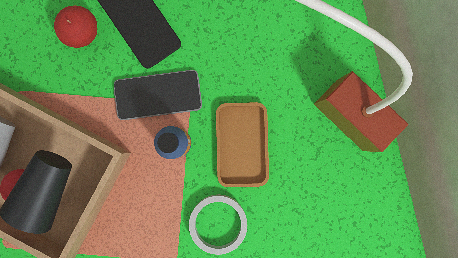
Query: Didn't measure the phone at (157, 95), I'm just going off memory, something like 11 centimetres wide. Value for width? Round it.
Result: 7 centimetres.
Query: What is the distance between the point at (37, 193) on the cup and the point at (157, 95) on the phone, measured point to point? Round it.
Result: 25 centimetres.
